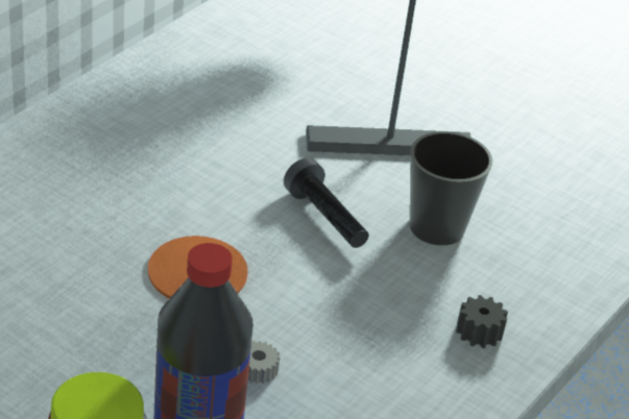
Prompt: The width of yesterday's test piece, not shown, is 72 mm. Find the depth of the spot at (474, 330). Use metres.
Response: 1.204 m from the camera.

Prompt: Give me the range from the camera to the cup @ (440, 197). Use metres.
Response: That's 1.266 m.

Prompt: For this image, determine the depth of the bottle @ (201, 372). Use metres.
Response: About 0.993 m.

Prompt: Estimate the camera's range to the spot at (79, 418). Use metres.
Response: It's about 0.981 m away.

